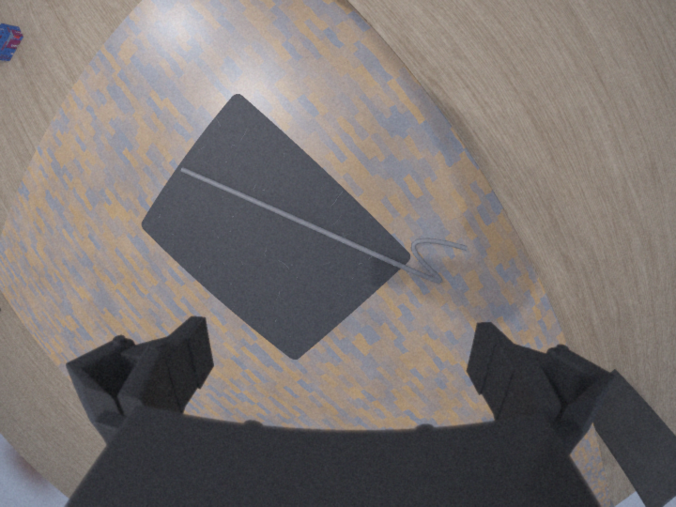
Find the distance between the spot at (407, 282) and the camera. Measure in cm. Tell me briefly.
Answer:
The scene depth at the spot at (407, 282) is 40.6 cm.
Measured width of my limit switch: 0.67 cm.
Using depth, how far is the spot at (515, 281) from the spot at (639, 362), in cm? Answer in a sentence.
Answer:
Going straight from the spot at (515, 281) to the spot at (639, 362) covers 179 cm.
